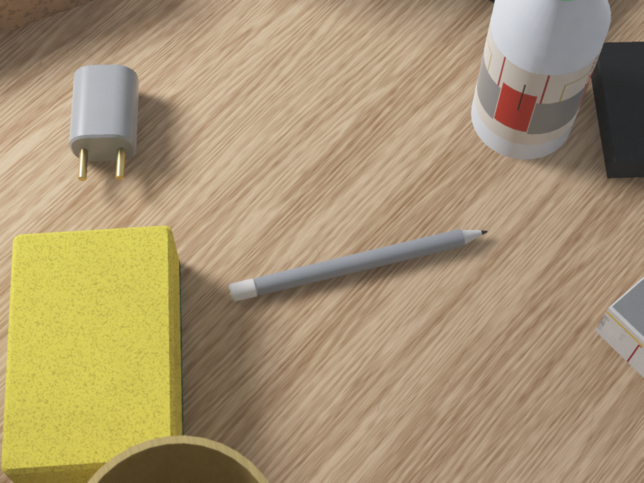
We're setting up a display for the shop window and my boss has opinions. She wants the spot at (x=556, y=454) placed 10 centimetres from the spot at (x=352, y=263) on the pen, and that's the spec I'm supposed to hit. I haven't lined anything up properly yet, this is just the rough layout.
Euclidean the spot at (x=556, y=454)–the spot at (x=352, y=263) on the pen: 13.2 centimetres.
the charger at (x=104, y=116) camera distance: 58.4 centimetres.
